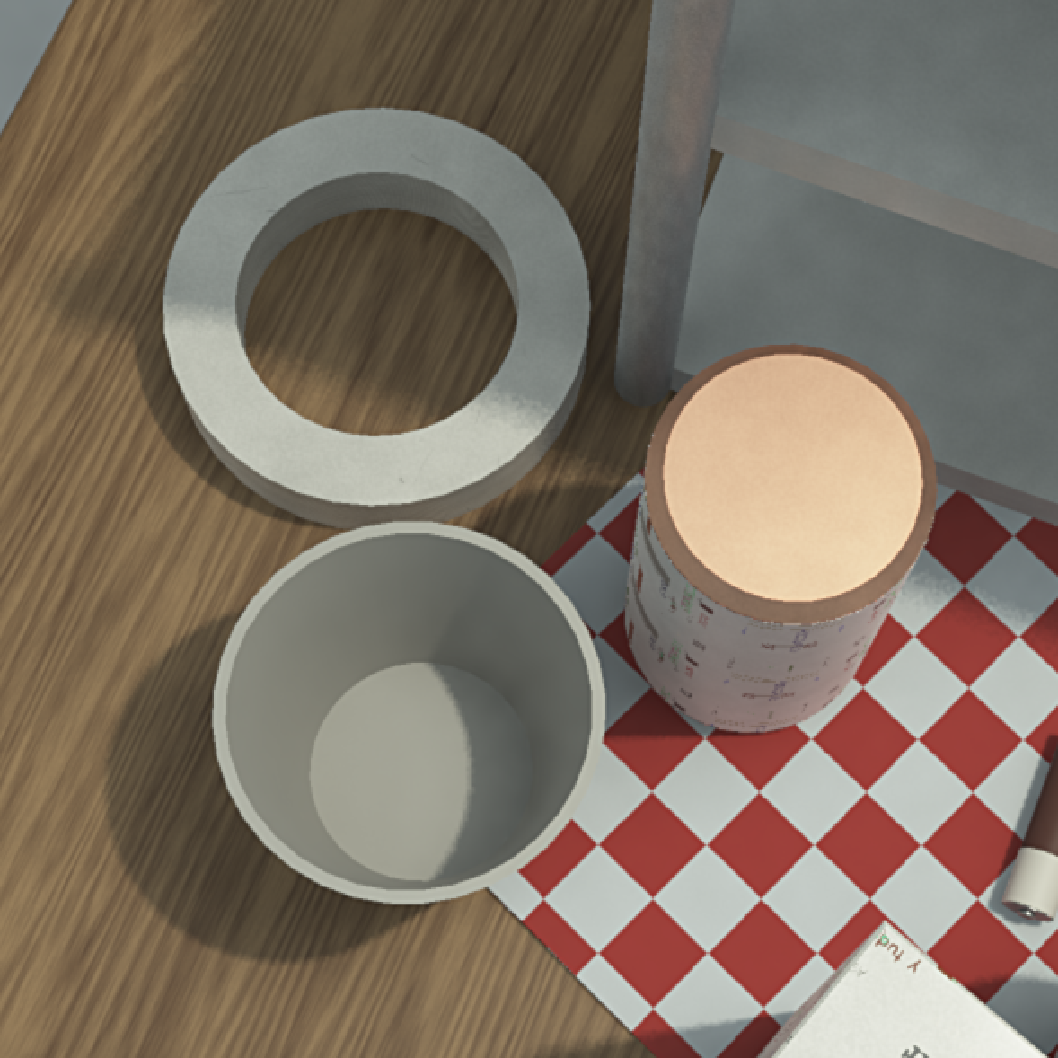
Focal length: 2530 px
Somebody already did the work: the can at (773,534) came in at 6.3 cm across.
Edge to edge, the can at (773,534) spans 6.3 cm.
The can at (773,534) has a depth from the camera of 56.5 cm.
